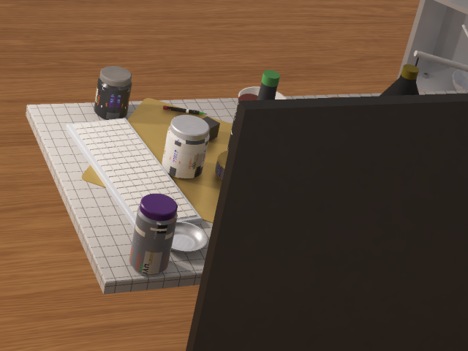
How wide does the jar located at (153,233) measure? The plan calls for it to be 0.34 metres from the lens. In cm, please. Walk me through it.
Distance from the camera ≈ 202.0 cm
Edges: (134, 230), (173, 237)
Size in pixels = √((173 - 134)² + (237 - 230)²) = 40 px
Focal length ≈ 1200 px
True size = distance from the camera · size in pixels / focal length = 202.0 · 40 / 1200 = 6.7 cm
